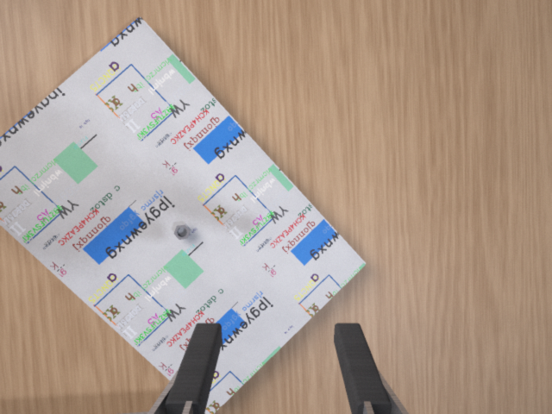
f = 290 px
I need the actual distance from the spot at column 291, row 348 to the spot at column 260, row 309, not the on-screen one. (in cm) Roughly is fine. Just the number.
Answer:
5
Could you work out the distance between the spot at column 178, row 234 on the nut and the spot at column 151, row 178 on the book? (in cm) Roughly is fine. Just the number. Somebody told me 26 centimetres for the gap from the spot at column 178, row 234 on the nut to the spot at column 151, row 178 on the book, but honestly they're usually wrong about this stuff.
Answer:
4
